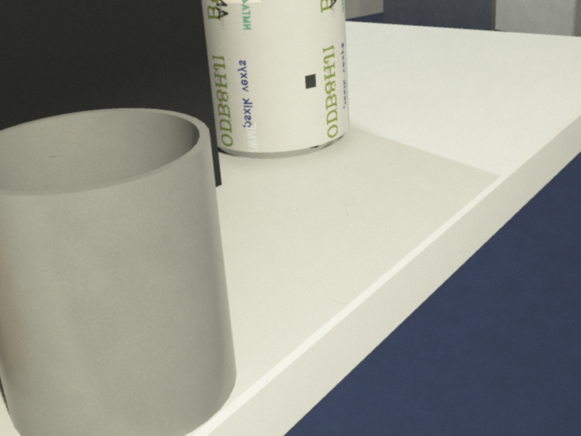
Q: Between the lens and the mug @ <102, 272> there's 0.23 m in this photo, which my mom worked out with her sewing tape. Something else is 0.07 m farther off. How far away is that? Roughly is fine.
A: 0.3 m
